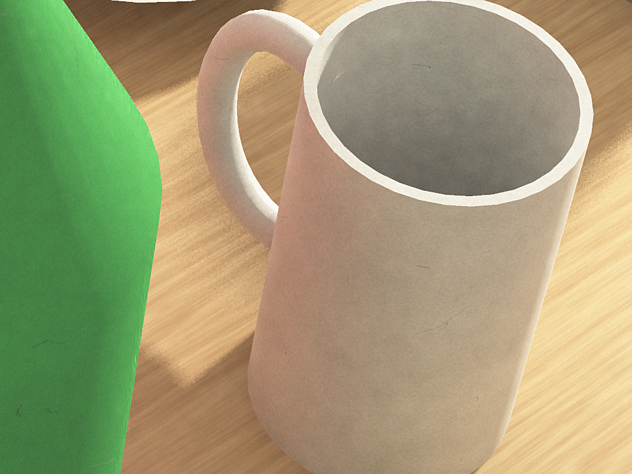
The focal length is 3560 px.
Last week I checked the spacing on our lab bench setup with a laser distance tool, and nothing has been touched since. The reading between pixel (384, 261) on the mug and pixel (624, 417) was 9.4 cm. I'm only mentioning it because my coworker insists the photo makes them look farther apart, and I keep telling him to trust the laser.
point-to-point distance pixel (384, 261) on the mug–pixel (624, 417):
9.4 cm
